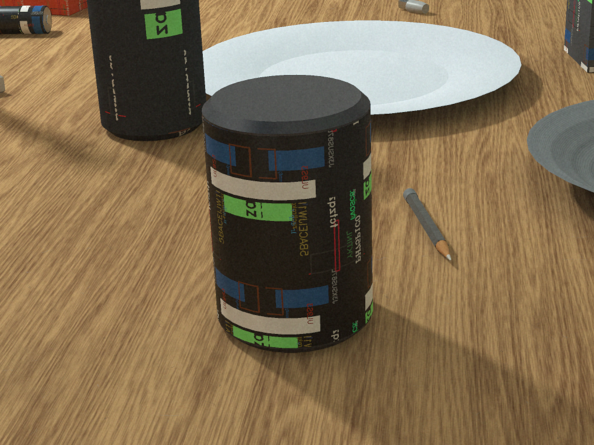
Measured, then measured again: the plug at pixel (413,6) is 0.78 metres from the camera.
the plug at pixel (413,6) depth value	0.78 metres
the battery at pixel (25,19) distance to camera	0.76 metres
